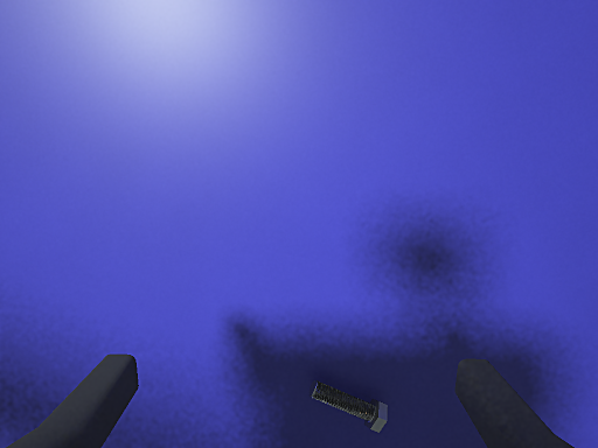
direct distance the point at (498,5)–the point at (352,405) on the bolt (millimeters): 176
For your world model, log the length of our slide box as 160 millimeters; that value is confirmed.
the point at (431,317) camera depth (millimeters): 179
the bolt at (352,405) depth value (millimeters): 179
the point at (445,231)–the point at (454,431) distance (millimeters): 105
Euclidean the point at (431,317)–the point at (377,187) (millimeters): 67
